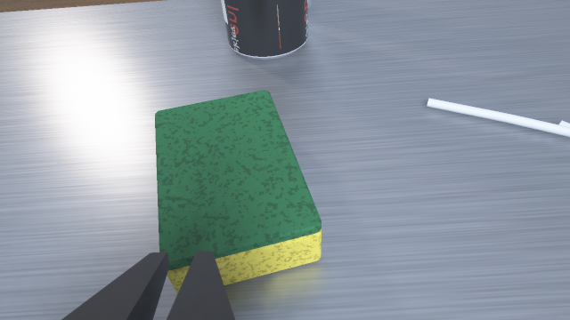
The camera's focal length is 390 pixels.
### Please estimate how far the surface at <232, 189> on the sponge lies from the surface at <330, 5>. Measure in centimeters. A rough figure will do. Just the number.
29

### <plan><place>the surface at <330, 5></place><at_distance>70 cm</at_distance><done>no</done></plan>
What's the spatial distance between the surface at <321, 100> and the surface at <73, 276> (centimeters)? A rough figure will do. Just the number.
20

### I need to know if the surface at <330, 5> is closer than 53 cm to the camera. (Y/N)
Y

